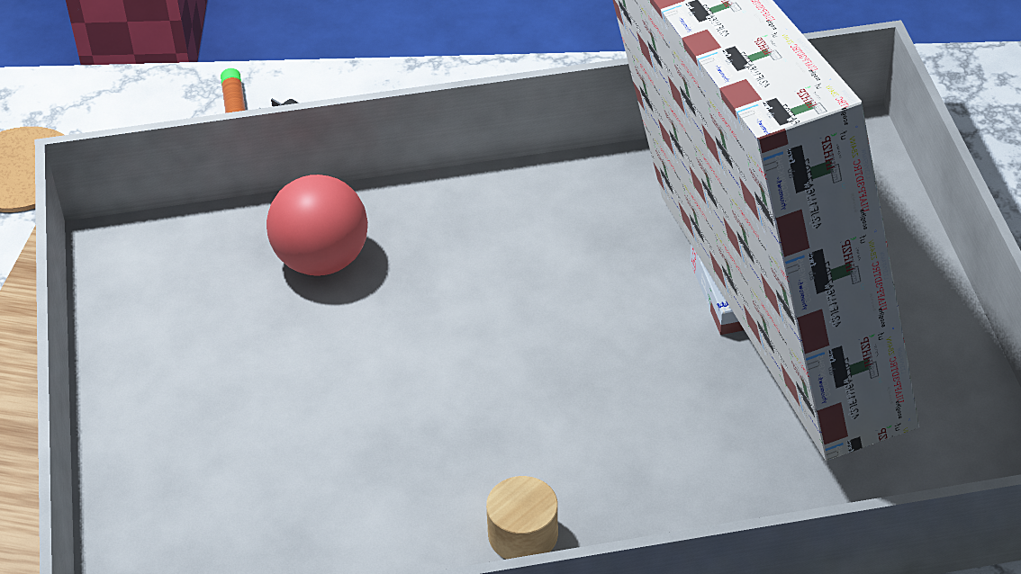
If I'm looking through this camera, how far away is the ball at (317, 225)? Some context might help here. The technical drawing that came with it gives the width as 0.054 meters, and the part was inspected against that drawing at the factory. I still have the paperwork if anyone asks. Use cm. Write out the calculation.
Actual span: about 5.4 cm (your figure)
Edges: (266, 224), (367, 224)
Span in the image = 367 - 266 = 101 px
Focal length: about 1950 px
Depth = focal length * actual span / span in the image = 1950 * 5.4 / 101 = 104.3 cm
